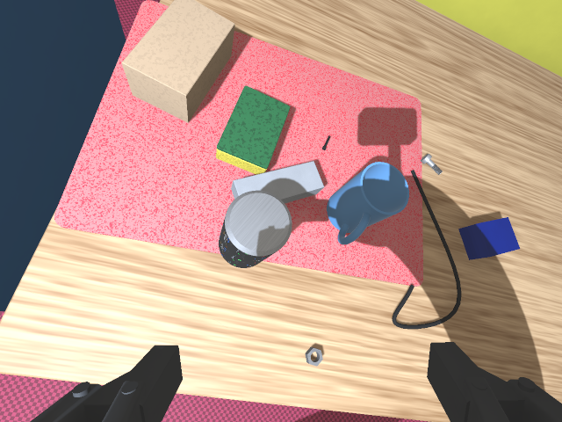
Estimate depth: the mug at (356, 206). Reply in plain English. The range from the camera to the mug at (356, 206) is 14 inches.
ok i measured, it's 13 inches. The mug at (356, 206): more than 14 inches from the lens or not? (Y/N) N.
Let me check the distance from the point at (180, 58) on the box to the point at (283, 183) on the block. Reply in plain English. The 3D distance between the point at (180, 58) on the box and the point at (283, 183) on the block comes to 7 inches.
